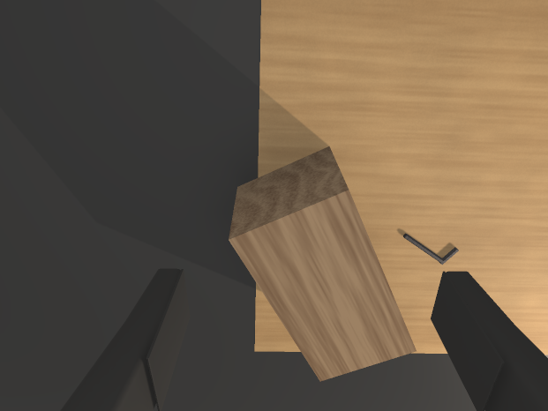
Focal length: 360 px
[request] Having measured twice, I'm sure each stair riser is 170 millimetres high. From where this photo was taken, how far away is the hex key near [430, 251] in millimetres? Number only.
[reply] 237
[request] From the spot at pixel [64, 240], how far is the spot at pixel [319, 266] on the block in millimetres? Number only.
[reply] 166
